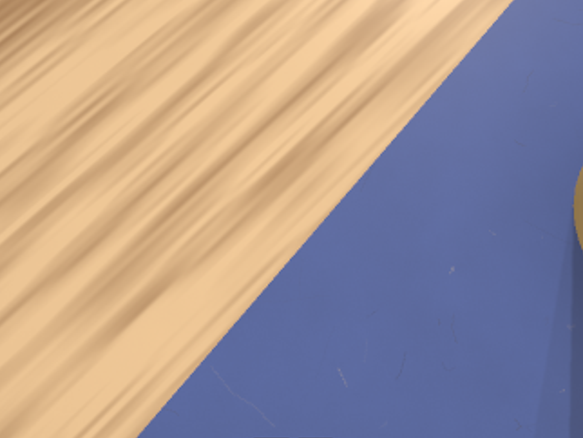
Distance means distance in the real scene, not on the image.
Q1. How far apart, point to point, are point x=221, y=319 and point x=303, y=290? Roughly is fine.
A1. 3 cm

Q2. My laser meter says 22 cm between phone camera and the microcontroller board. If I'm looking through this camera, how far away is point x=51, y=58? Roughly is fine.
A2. 26 cm

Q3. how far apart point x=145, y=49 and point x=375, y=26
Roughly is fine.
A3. 9 cm

